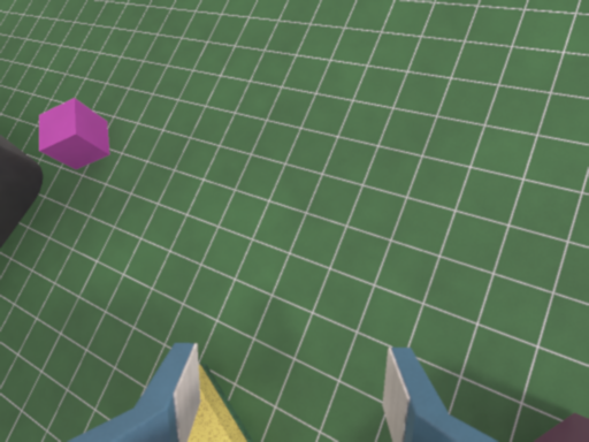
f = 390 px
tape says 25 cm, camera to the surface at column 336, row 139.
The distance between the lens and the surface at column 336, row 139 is 25 cm.
